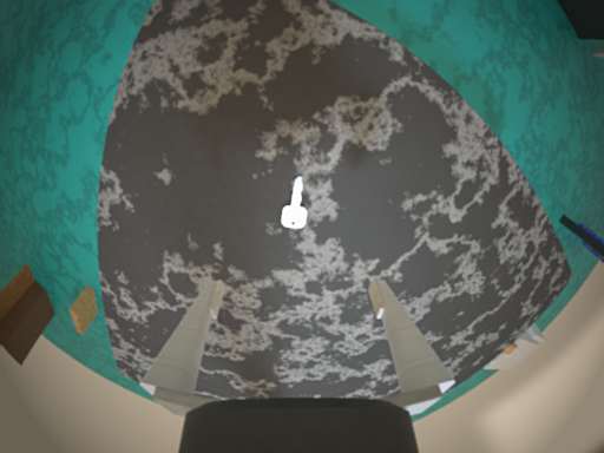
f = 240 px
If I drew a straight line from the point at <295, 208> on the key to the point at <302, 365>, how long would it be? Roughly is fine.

approximately 10 inches

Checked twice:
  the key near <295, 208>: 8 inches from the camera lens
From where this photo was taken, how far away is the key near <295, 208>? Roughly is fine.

8 inches

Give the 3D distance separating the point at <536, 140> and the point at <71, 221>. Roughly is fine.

approximately 123 inches

